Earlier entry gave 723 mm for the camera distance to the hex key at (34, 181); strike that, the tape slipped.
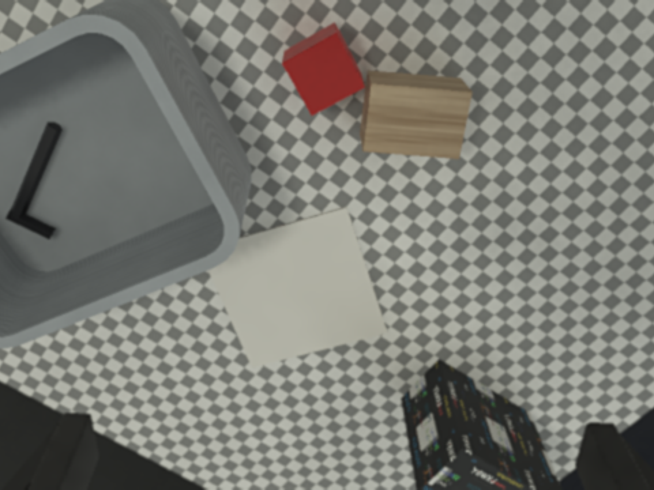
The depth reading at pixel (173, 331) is 479 mm.
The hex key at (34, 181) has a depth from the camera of 413 mm.
